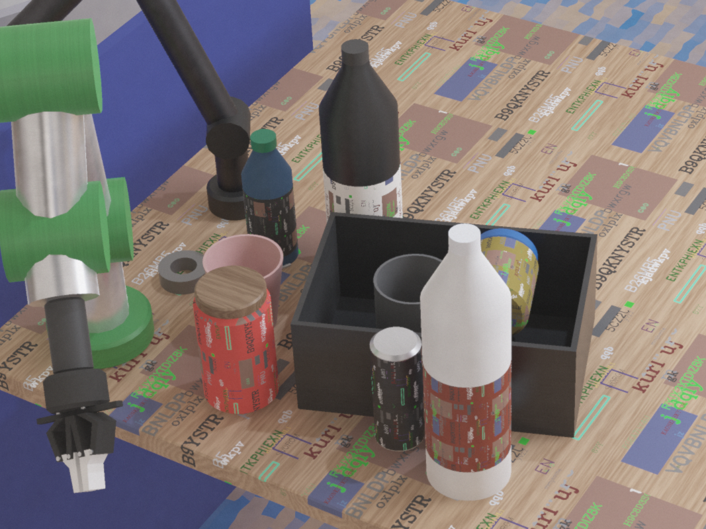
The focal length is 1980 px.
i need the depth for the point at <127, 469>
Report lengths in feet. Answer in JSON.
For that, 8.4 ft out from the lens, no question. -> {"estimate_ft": 8.4}
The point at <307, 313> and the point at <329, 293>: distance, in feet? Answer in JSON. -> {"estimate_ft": 0.3}
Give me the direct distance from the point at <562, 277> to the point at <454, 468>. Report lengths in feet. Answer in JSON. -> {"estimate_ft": 0.9}
